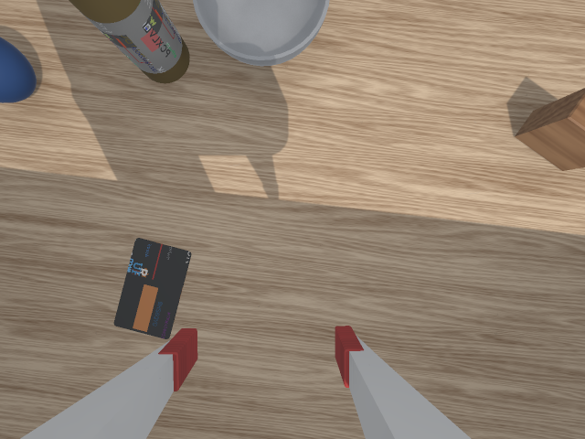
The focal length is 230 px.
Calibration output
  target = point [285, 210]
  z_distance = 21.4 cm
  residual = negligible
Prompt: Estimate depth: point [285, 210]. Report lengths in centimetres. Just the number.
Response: 21.4

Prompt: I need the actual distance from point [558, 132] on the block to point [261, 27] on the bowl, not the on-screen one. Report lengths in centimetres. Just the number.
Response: 26.6

